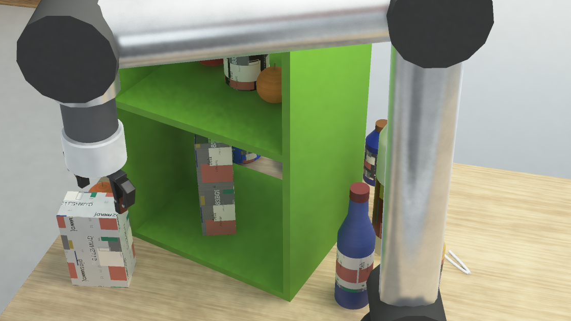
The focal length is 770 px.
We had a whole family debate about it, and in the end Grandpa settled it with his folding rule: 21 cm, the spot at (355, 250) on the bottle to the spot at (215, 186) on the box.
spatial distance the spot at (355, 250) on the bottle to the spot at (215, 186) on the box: 21 cm
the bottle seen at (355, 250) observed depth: 88 cm
